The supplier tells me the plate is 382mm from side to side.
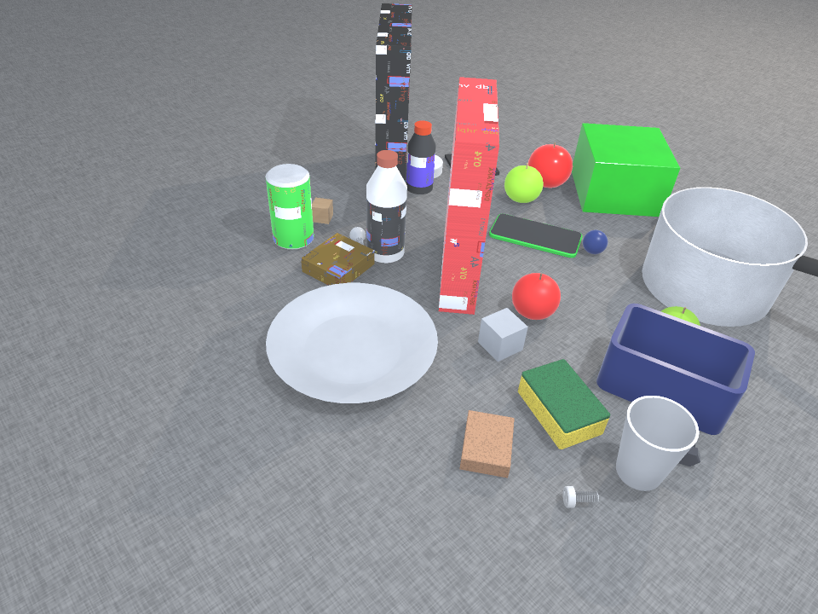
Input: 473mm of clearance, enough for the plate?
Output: yes
